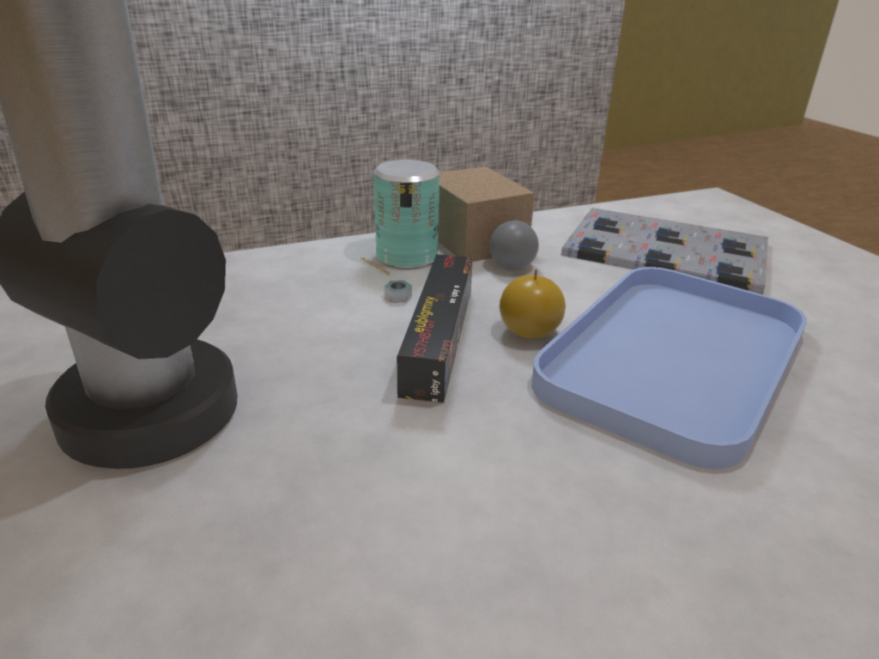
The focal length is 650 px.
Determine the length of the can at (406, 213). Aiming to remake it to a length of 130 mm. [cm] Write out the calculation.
Depth ≈ 74.6 cm
Edges: (406, 160), (406, 269)
Apparent size = 269 - 160 = 109 px
Physical size = depth * apparent size / focal length = 74.6 * 109 / 650 = 12.5 cm
